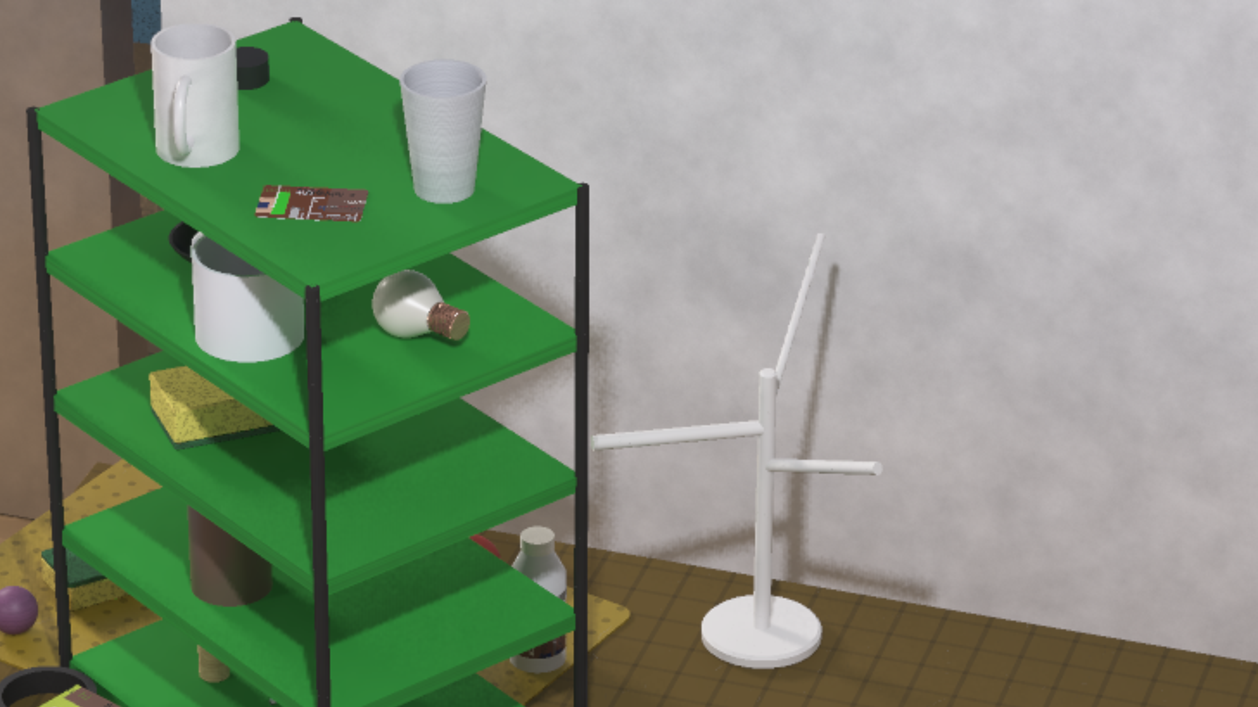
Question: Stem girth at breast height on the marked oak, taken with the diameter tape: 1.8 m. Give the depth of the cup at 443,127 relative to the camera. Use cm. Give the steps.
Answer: Actual span ≈ 5.8 cm
Edge pixels: (406, 127), (478, 135)
Span in the image = √((478 - 406)² + (135 - 127)²) = 72 px
Focal length ≈ 5170 px
Distance = focal length × actual span / span in the image = 5170 × 5.8 / 72 = 416.5 cm
